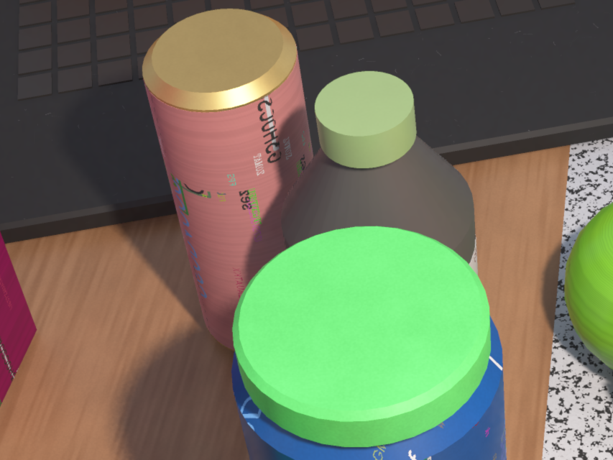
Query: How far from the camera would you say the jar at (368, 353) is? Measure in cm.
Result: approx. 39.5cm
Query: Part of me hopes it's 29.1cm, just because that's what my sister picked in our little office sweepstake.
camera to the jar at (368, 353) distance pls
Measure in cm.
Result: approx. 39.5cm
